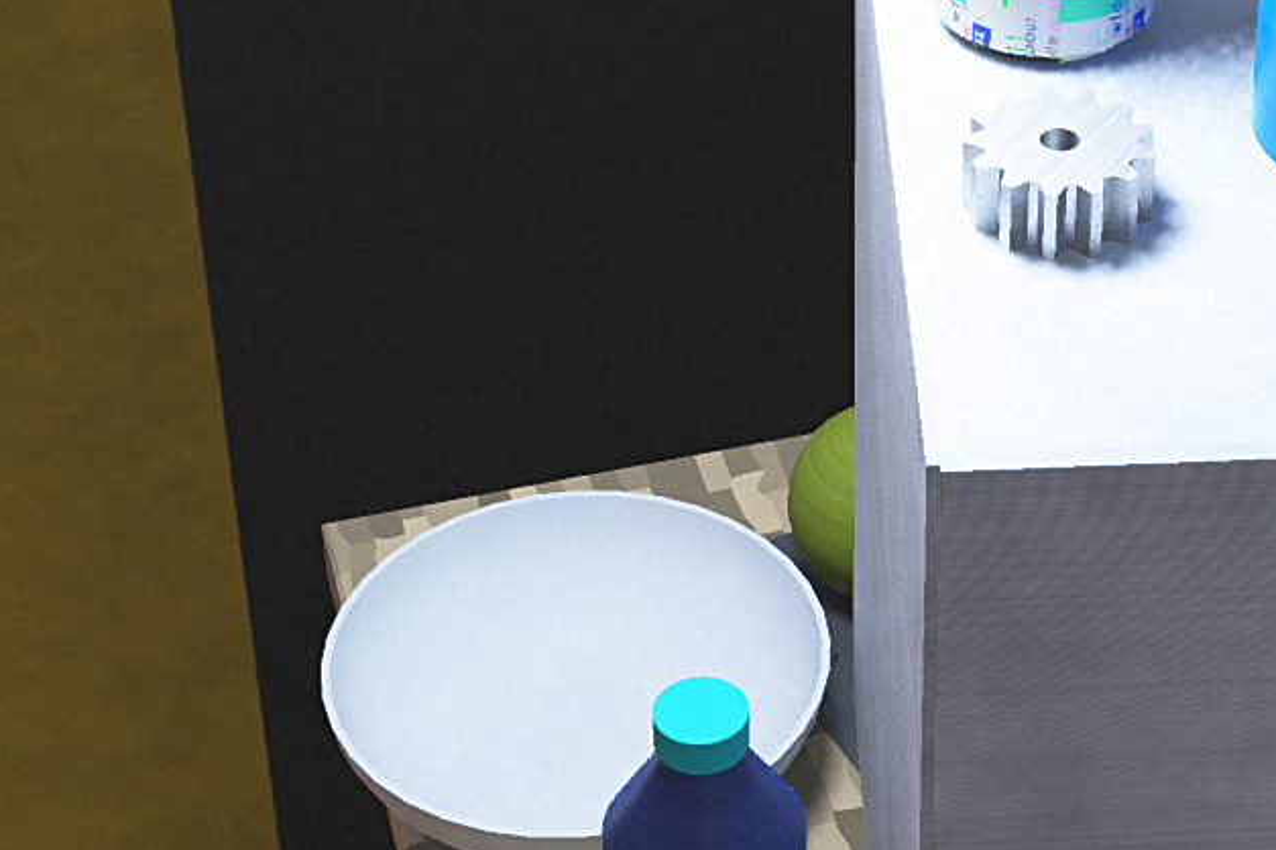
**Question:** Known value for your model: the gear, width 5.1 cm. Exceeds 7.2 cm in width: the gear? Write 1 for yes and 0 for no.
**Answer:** 0

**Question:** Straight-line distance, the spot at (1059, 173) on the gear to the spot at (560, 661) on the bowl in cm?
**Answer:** 48.3 cm

